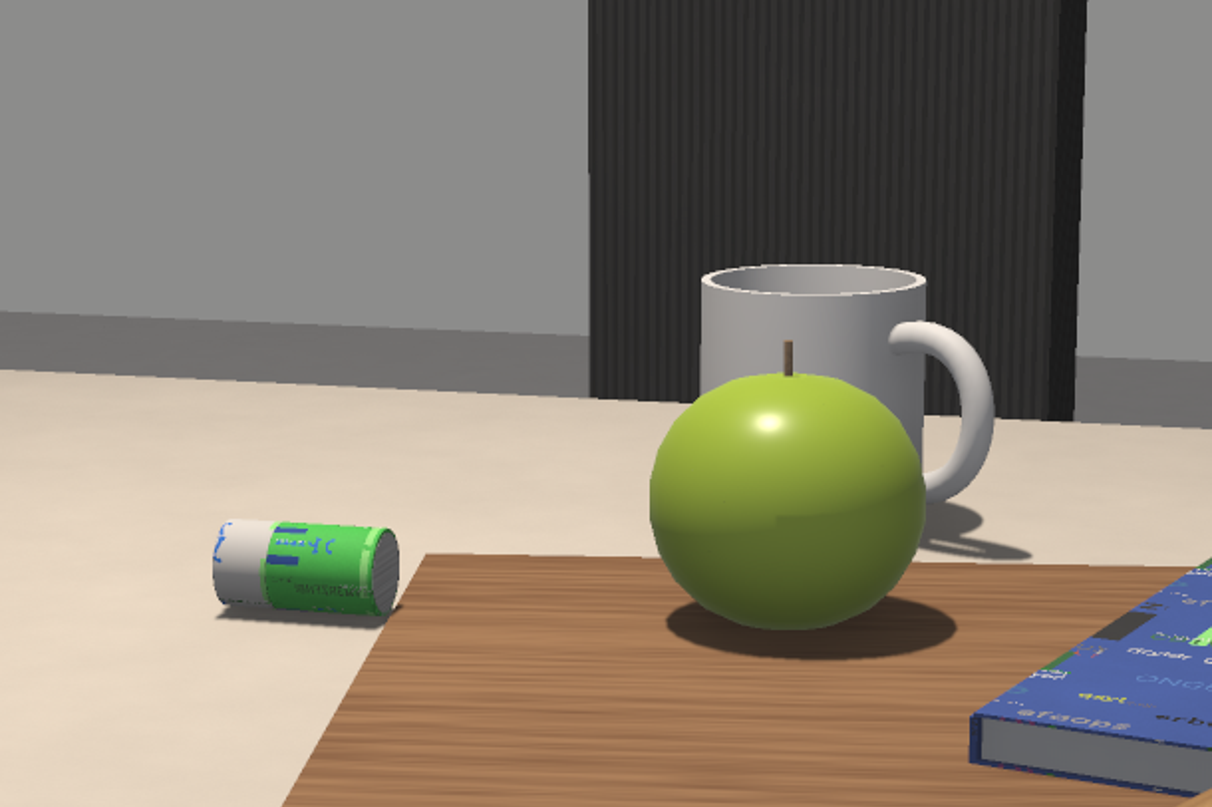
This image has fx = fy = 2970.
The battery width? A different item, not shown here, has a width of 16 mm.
25 mm
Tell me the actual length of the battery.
54 mm
